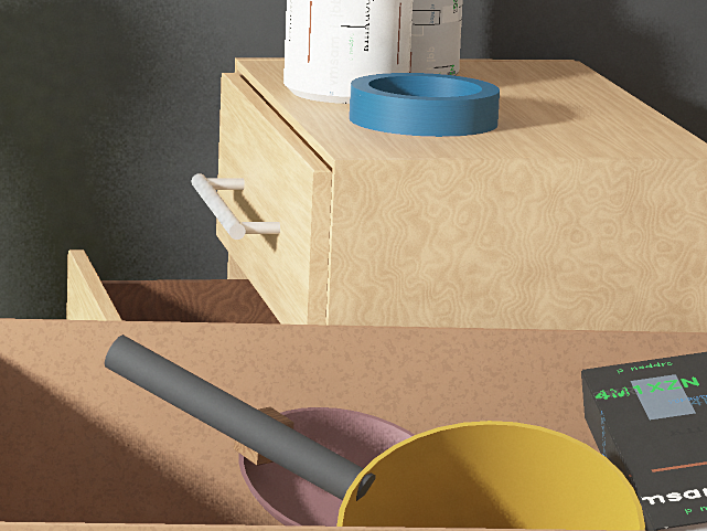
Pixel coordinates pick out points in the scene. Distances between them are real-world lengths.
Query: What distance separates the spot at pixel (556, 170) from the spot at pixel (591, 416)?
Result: It comes to 0.19 metres.
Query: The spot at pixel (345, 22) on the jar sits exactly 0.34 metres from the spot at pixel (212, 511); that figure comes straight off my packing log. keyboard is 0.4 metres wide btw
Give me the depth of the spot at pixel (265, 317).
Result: It's 2.2 metres away.
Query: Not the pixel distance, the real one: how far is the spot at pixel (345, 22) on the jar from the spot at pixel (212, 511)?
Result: I get 0.34 metres.
